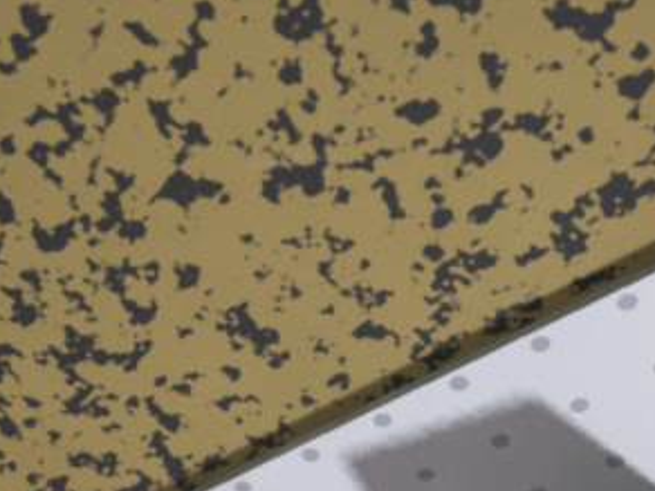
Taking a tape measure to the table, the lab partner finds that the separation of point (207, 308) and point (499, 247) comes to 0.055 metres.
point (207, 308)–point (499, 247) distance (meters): 0.055
